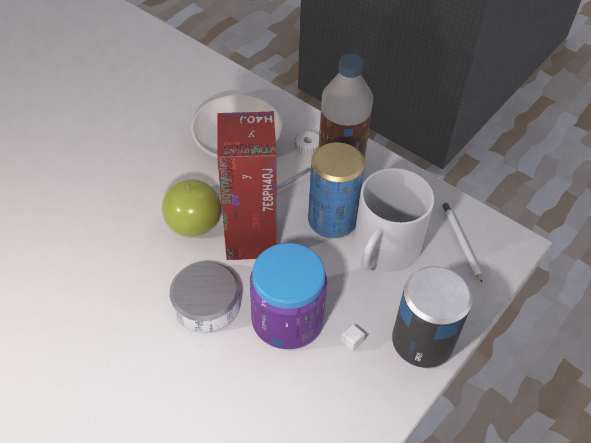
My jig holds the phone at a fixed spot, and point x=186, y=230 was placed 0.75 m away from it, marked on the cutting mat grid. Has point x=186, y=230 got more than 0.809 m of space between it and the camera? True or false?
false

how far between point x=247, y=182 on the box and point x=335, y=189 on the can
0.098 m

